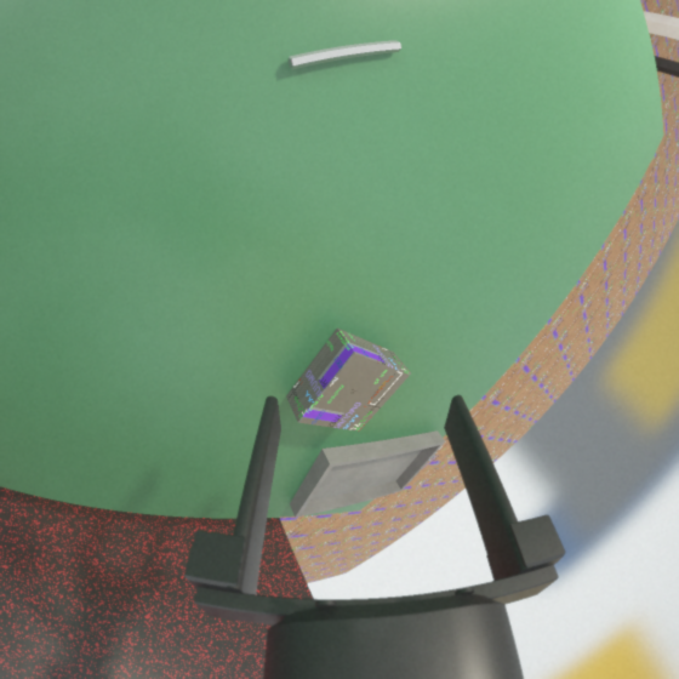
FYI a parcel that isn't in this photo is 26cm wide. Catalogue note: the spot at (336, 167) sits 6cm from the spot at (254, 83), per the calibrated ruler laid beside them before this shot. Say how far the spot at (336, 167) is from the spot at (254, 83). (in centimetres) 6cm
